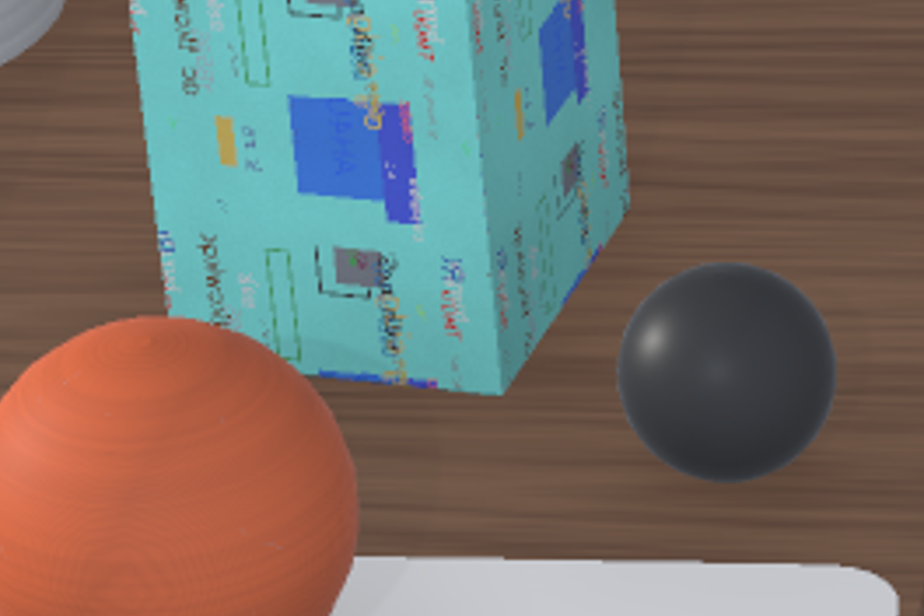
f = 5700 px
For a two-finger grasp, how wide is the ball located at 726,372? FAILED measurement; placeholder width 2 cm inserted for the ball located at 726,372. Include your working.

Distance ≈ 102.1 cm
Edges: (617, 372), (834, 372)
Span in the image = 834 − 617 = 217 px
Physical span = distance × span in the image ÷ focal length = 102.1 × 217 ÷ 5700 = 3.9 cm
